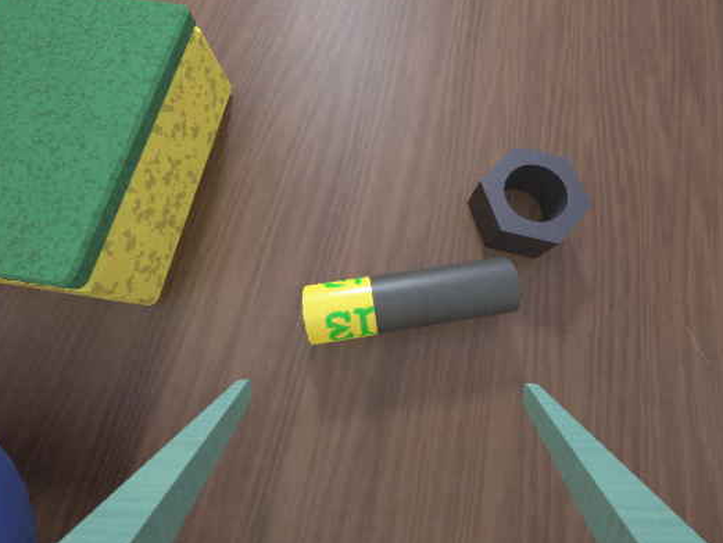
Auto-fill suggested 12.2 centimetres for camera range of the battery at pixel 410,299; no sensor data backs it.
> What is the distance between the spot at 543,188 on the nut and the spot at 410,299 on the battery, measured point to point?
The segment joining the spot at 543,188 on the nut and the spot at 410,299 on the battery has a length of 6.6 centimetres.
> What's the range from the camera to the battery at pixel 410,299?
The battery at pixel 410,299 sits 9.5 centimetres from the camera.
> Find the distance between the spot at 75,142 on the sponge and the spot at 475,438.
Between the spot at 75,142 on the sponge and the spot at 475,438, the distance is 14.3 centimetres.
